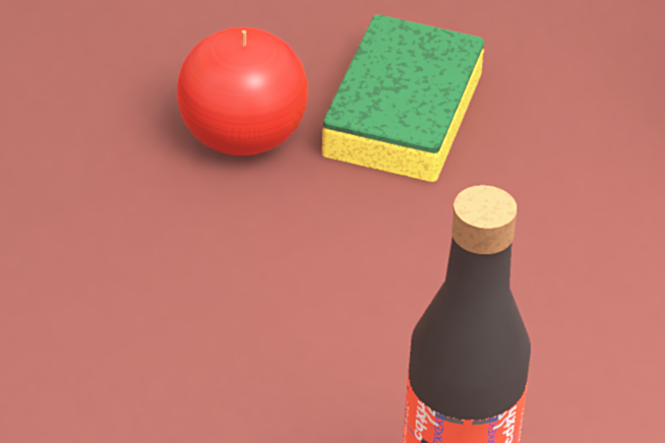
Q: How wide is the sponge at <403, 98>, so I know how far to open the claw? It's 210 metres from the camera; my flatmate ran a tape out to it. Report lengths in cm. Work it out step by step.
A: 210 metres can't be right, so I'll go by the picture.
Depth: about 167.6 cm
Edges: (341, 83), (465, 111)
Size in pixels = sqrt((465 - 341)^2 + (111 - 83)^2) = 127 px
Focal length: about 2720 px
True size = depth * size in pixels / focal length = 167.6 * 127 / 2720 = 7.8 cm
